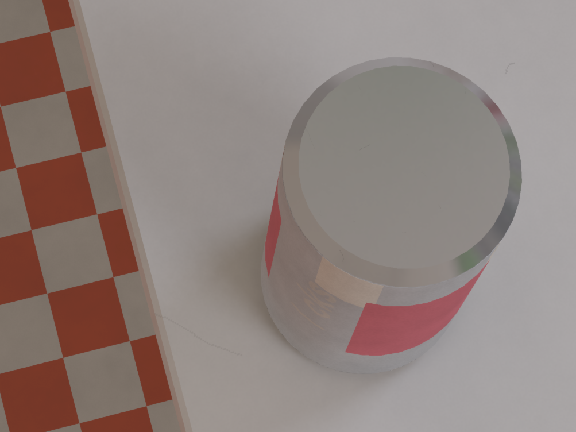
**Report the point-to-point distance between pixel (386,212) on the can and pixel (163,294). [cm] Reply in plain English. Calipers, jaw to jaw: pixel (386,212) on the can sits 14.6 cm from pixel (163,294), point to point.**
Based on your figure, 14.6 cm.

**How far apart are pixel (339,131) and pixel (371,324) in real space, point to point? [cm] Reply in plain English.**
Straight line: 7.1 cm.

